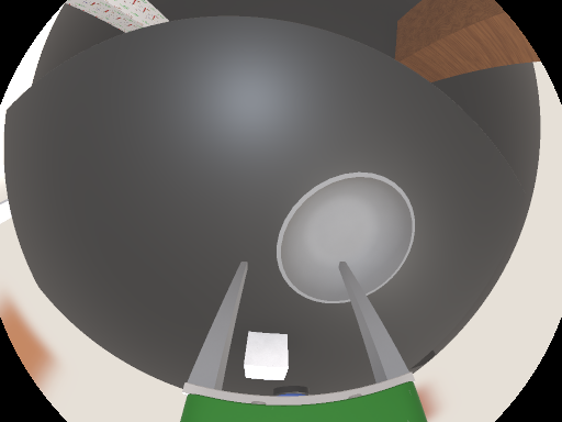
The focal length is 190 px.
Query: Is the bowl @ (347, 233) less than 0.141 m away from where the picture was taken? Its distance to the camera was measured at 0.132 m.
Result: Yes.
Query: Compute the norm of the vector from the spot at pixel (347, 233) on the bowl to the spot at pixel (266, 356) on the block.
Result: About 0.146 m.
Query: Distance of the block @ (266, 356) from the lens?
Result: About 0.148 m.
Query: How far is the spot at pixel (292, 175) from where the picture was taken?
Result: About 0.121 m.
